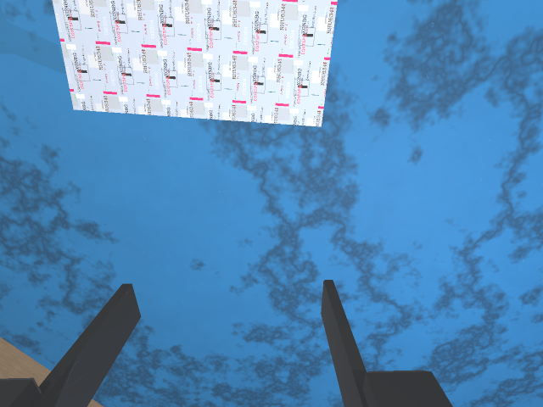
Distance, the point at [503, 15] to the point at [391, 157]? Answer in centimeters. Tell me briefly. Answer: ~17.2 centimetres
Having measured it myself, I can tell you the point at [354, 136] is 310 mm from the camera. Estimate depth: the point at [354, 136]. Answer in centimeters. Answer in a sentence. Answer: The camera is 31 centimetres from the point at [354, 136].
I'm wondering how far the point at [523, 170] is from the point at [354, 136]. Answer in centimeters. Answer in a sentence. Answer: I get 22.6 centimetres.
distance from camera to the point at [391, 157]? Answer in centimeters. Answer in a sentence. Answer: The depth is 31.8 centimetres.
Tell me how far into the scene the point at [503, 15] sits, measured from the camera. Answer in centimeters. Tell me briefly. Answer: 26.5 centimetres from the camera.
